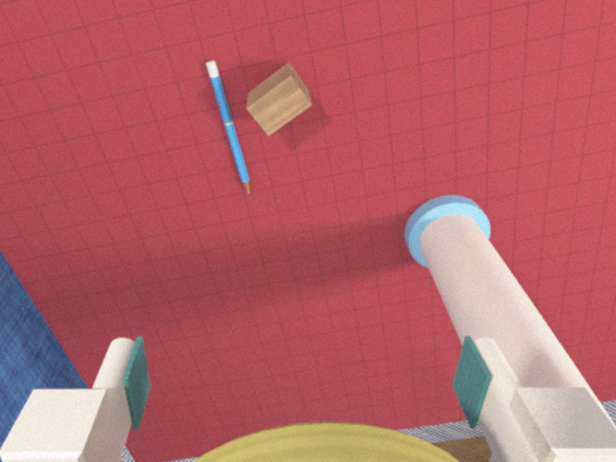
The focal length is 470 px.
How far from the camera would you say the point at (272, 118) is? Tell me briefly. The depth is 411 millimeters.
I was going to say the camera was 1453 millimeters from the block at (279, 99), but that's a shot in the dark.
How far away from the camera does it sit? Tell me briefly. About 402 millimeters.
